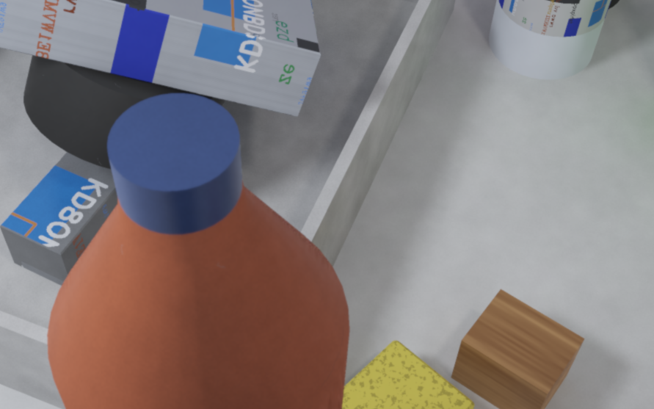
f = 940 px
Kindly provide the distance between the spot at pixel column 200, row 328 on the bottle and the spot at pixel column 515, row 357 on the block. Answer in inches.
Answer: 11.5 inches
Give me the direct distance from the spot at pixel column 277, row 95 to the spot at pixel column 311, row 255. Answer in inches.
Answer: 10 inches
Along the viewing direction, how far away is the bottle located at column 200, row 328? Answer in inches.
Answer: 9.1 inches
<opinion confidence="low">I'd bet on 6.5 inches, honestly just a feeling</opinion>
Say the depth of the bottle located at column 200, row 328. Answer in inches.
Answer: 9.1 inches
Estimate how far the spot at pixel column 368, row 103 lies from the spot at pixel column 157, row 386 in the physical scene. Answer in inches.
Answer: 13.3 inches
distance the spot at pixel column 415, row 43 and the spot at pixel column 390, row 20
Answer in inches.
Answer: 4.3 inches
